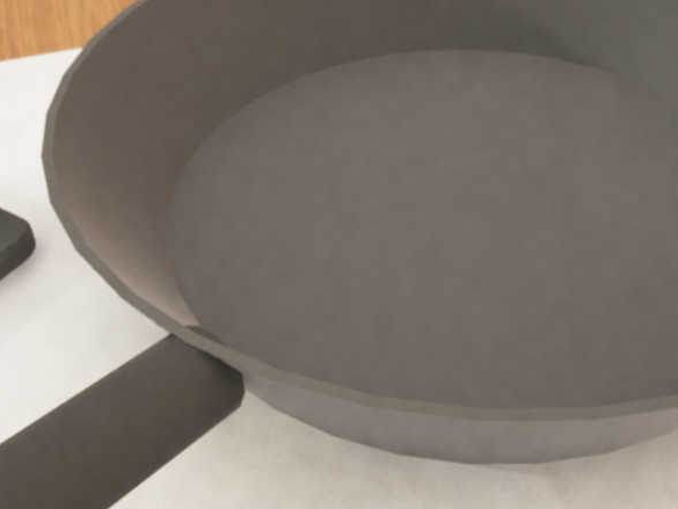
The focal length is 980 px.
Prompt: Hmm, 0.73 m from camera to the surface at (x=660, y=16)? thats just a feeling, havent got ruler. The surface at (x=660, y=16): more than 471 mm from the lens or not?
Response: nope

